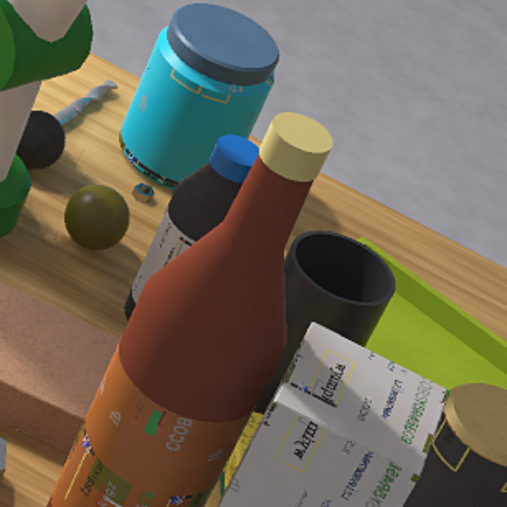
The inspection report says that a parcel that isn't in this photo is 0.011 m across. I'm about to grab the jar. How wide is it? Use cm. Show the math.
Distance ≈ 138.8 cm
Opposite edges: (144, 74), (254, 122)
Size in pixels = √((254 − 144)² + (122 − 74)²) = 120 px
Focal length ≈ 2030 px
True size = distance × size in pixels ÷ focal length = 138.8 × 120 ÷ 2030 = 8.2 cm
